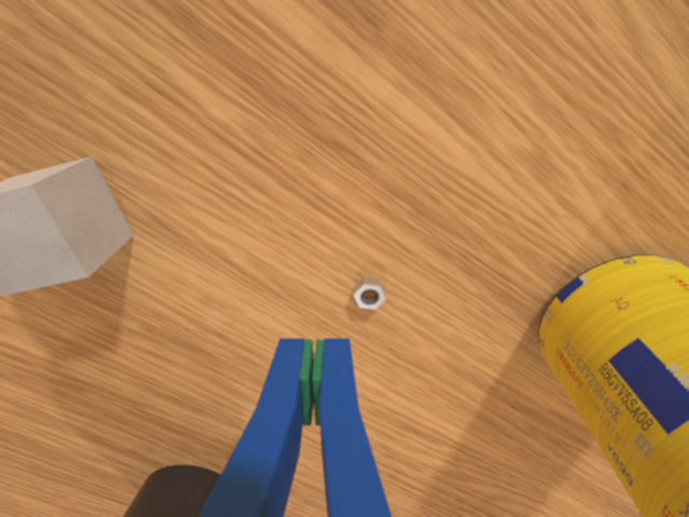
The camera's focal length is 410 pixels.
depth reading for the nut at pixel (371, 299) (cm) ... 19
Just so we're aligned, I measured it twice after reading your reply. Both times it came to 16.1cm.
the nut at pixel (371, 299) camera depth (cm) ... 16.1
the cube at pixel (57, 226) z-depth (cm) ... 11.6
